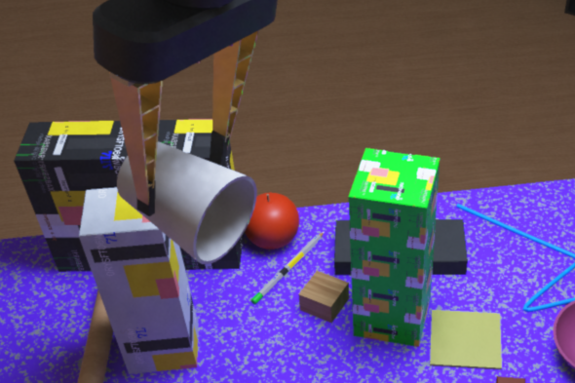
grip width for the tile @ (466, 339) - 7.3 cm
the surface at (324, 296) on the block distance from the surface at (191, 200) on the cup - 31.8 cm
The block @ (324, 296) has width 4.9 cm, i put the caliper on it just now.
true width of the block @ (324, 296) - 4.9 cm
